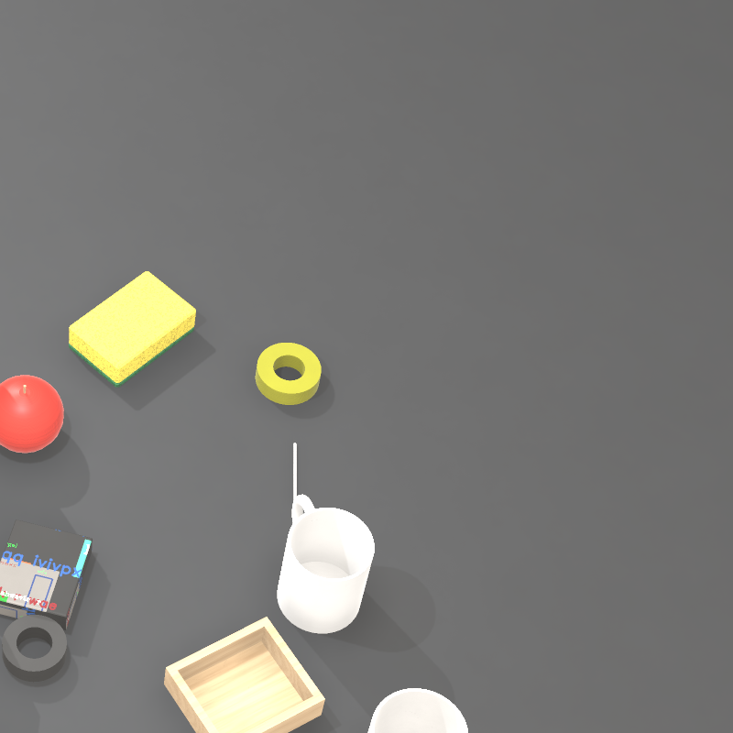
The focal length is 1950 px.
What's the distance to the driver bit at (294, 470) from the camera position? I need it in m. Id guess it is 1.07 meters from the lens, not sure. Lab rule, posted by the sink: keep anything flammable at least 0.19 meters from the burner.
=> Roughly 1.88 meters.
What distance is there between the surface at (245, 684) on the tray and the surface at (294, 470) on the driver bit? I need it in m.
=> Estimated: 0.24 meters.
